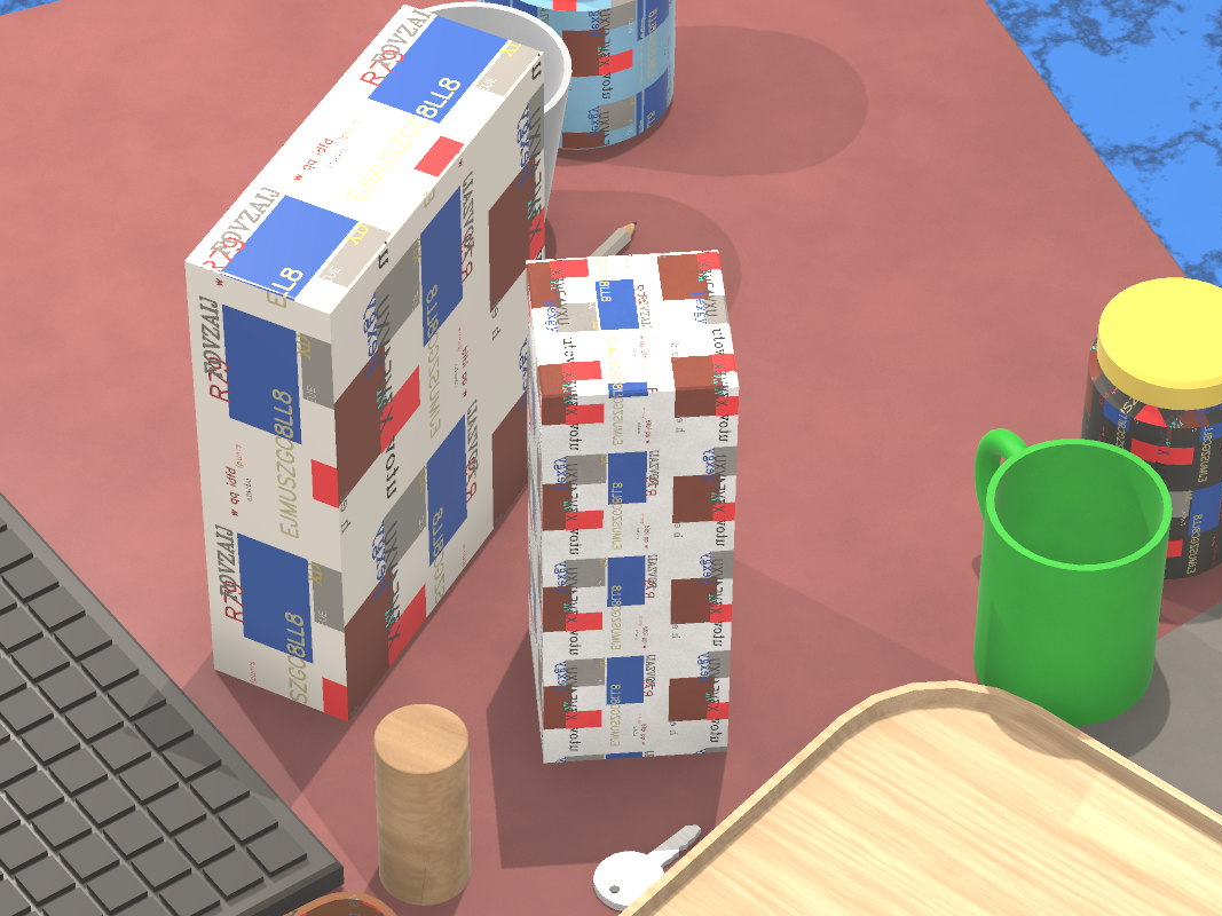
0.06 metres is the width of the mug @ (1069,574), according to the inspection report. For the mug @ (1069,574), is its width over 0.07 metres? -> nope
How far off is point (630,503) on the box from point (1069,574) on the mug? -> about 0.15 metres
